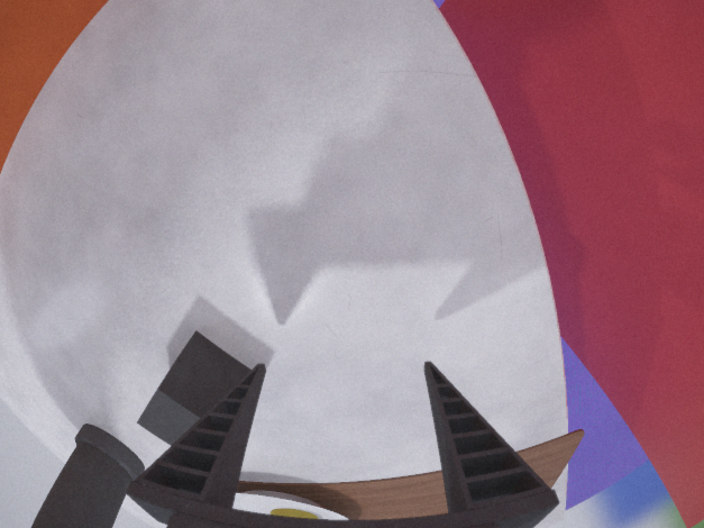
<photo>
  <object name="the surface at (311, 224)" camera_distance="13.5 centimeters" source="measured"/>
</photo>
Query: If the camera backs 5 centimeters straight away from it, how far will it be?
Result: 18.5 centimeters.
